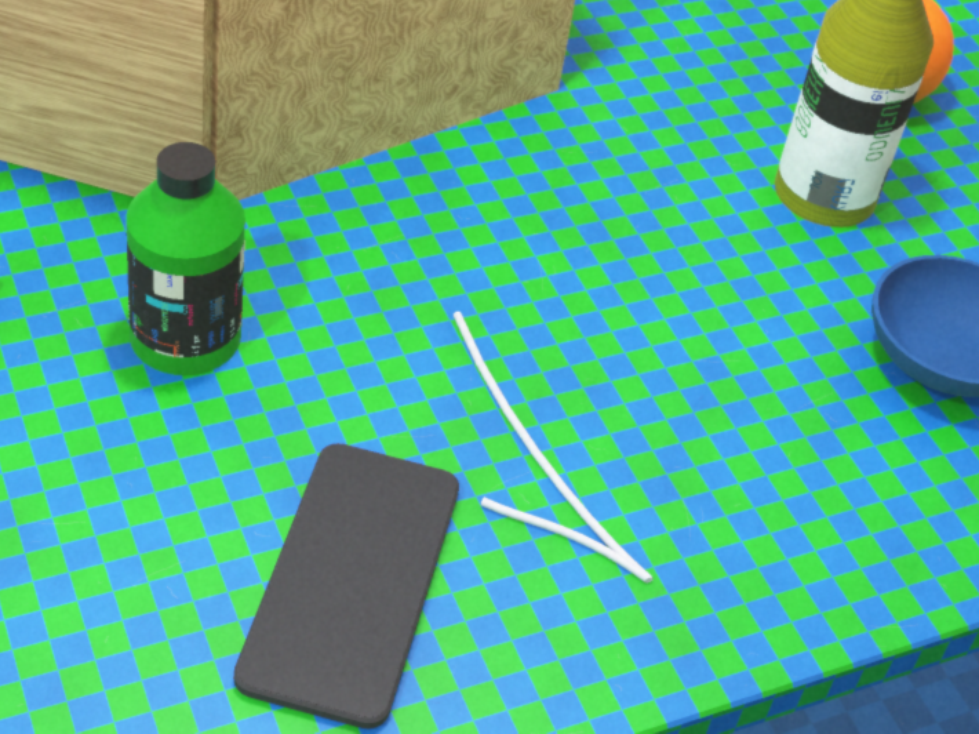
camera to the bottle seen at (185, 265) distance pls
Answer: About 92.6cm.
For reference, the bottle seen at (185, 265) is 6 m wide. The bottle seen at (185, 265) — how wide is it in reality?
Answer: I think there's been a mix-up: it looks like 6cm, not 6 m.
